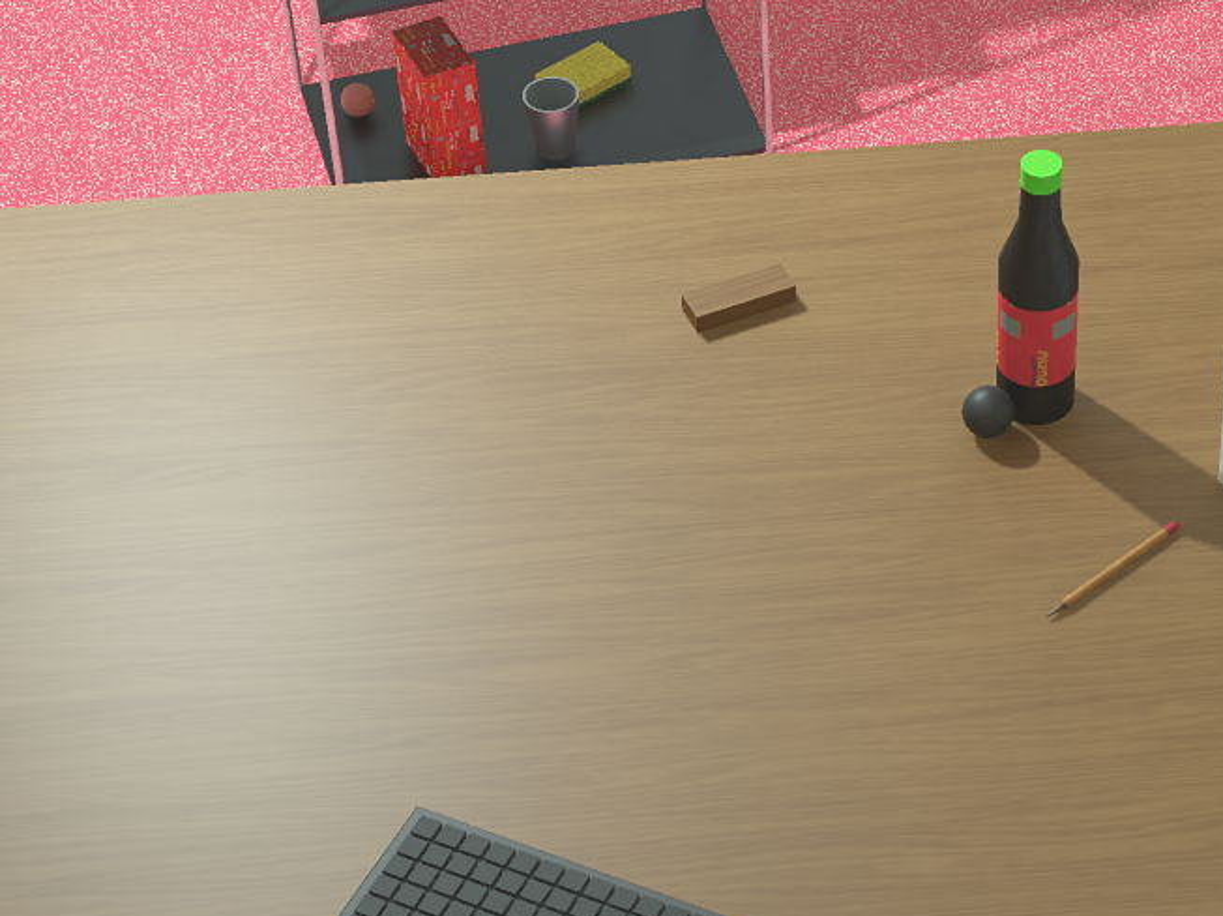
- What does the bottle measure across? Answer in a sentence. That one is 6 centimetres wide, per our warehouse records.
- Width-wise, the bottle comes in at 6 centimetres.
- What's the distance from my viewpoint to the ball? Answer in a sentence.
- The z-distance from the camera to the ball is 293 centimetres.
